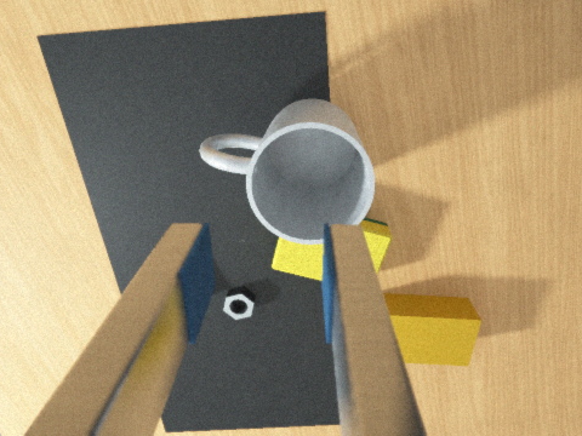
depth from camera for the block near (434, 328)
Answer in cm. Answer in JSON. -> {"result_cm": 34}
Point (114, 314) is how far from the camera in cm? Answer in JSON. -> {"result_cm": 7.8}
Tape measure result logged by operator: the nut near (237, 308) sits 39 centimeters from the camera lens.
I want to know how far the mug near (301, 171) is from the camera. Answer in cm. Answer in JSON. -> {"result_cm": 33.1}
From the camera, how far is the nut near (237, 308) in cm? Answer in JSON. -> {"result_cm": 39}
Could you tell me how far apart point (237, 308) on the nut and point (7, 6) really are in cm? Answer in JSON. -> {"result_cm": 30}
